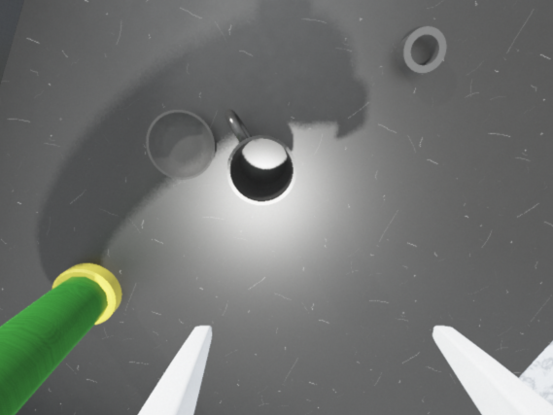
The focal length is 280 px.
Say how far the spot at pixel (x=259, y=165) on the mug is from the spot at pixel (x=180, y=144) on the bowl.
104 millimeters
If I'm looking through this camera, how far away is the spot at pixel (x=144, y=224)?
378 millimeters
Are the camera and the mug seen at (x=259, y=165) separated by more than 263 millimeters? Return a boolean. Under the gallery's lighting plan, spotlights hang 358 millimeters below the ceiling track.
True
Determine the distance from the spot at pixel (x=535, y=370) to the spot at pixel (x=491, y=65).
1902 millimeters
